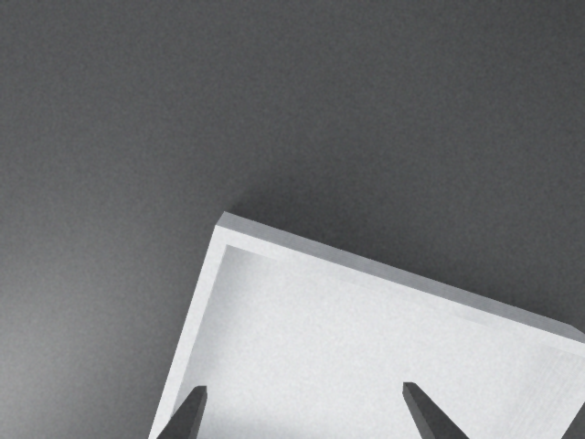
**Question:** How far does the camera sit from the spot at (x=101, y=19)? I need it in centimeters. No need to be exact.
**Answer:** approximately 12 cm

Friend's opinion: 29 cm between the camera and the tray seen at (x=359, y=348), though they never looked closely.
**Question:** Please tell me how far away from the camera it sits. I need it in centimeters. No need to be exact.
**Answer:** approximately 16 cm

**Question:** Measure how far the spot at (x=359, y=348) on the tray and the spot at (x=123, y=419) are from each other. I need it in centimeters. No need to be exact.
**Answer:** approximately 12 cm

